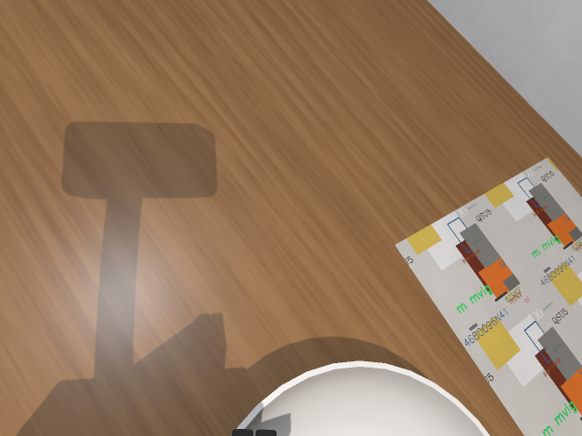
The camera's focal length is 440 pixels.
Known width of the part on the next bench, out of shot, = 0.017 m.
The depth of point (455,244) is 0.349 m.
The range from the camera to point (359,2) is 0.448 m.
